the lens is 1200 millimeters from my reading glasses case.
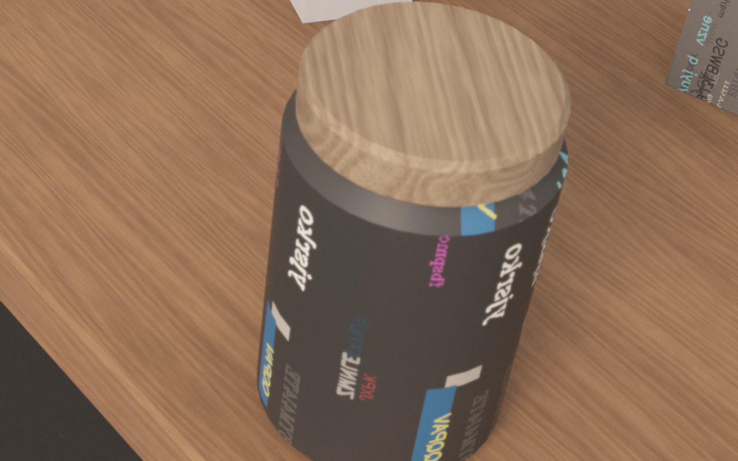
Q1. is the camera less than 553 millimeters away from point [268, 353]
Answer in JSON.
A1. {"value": true}

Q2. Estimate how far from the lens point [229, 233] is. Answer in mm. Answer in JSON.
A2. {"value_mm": 503}

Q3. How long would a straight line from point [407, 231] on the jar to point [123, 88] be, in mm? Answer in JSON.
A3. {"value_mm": 228}

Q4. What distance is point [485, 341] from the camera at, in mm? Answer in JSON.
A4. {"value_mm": 395}

